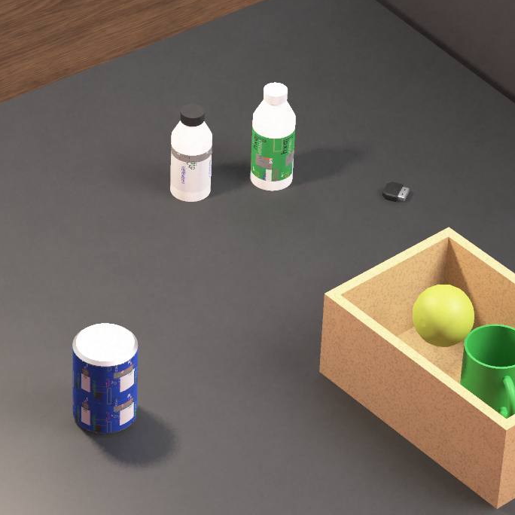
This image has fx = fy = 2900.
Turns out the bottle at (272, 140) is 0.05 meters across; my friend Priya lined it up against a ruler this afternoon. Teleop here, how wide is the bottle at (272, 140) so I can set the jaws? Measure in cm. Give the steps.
Physical size ≈ 5.0 cm, as given
So the width is 5.0 cm.
